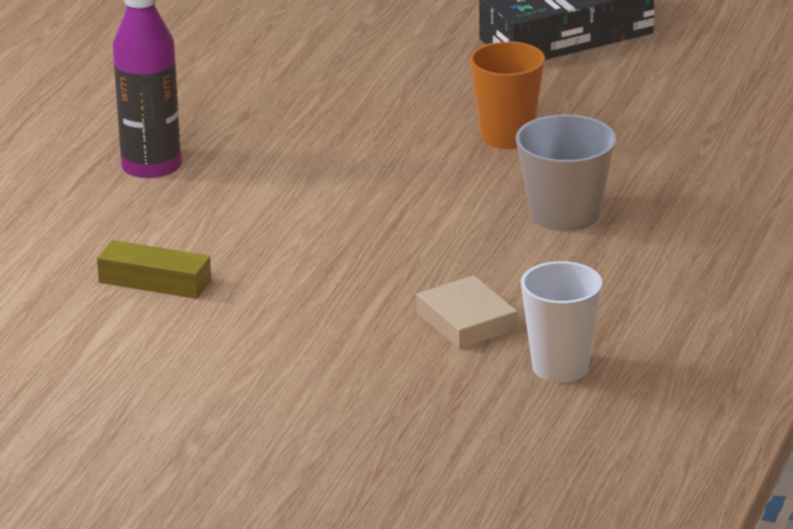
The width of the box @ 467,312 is 0.07 meters.
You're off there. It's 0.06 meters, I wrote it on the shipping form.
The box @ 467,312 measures 0.06 meters across.
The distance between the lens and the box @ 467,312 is 2.41 meters.
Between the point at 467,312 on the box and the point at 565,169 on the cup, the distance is 0.17 meters.
